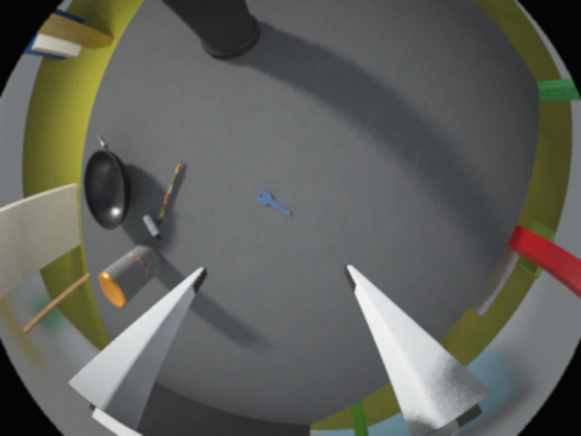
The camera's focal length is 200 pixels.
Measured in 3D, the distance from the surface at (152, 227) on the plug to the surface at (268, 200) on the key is 8 inches.
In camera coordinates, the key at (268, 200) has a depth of 11 inches.
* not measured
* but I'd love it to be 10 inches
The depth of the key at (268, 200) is 11 inches.
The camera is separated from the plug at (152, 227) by 11 inches.
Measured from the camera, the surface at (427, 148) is 9 inches away.
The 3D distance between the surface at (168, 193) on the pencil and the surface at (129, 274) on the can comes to 6 inches.
